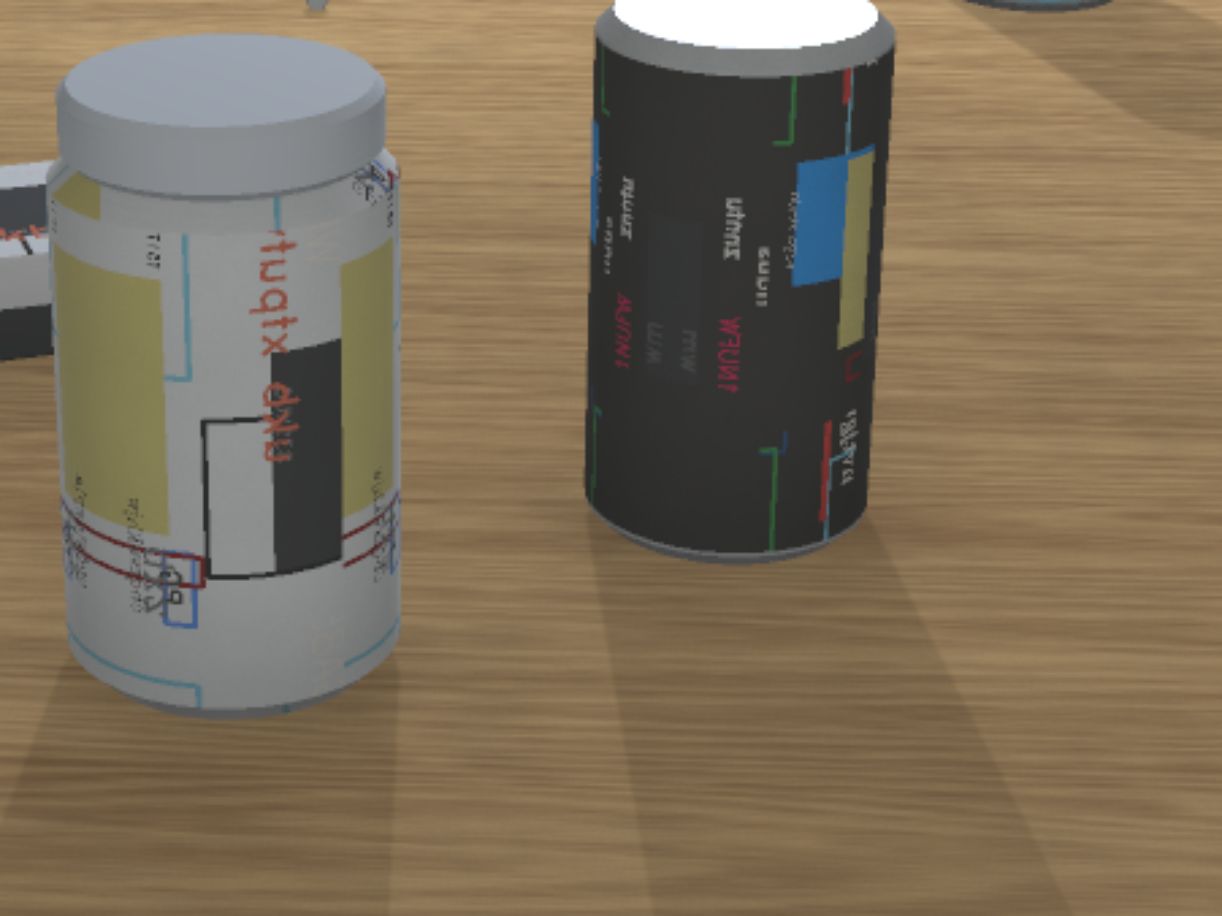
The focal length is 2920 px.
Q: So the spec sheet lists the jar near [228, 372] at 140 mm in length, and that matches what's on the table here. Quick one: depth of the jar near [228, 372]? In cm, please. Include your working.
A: Actual span = 14.0 cm (as stated)
Edge pixels: (223, 33), (223, 719)
Span in the image = 719 - 33 = 686 px
Depth = focal length * actual span / span in the image = 2920 * 14.0 / 686 = 59.6 cm
